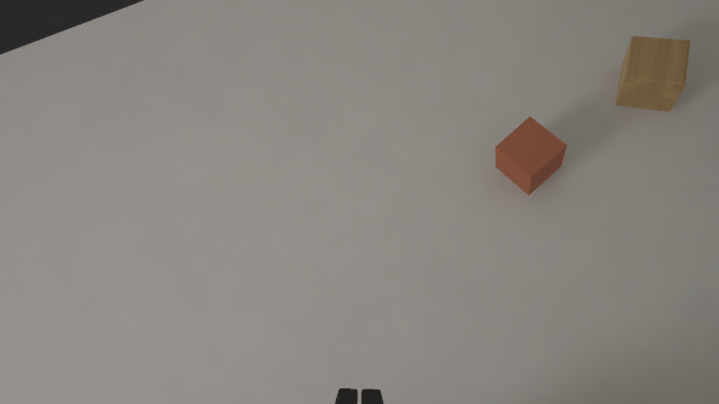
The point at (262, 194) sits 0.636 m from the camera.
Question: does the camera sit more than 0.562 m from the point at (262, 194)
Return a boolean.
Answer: true

